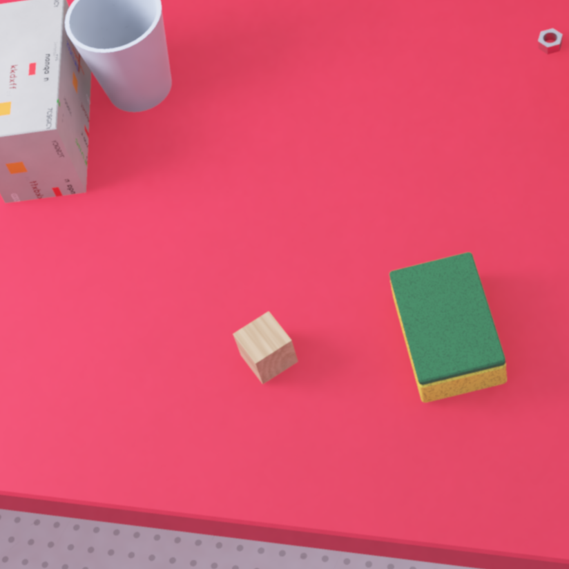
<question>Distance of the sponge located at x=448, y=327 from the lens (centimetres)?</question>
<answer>It's about 92 cm away.</answer>
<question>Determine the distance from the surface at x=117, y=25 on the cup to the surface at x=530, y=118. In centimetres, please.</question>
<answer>About 31.8 cm, straight-line.</answer>
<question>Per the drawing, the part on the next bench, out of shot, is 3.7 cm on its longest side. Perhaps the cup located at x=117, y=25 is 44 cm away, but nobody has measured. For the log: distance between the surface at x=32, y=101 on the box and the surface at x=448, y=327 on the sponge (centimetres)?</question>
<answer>It's about 33.8 cm.</answer>
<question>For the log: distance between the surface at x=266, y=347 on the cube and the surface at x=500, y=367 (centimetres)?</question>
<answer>15.1 cm</answer>
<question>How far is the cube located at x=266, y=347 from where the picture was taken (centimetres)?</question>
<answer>Somewhere near 93.7 cm.</answer>
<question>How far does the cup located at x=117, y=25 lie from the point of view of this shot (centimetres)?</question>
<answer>109.5 cm from the camera.</answer>
